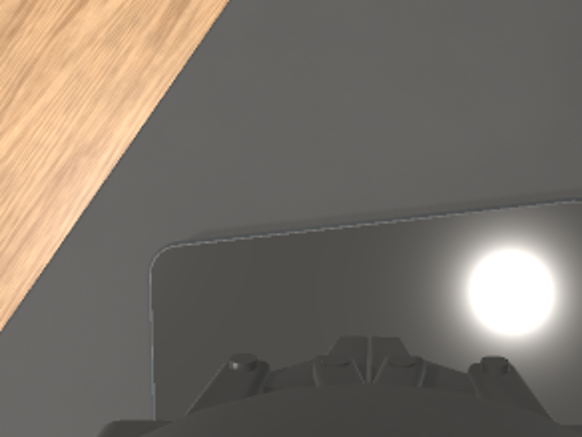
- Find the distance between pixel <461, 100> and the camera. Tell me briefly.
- 30 cm.
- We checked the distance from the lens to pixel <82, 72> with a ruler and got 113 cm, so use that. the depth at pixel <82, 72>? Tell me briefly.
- That's 113 cm.
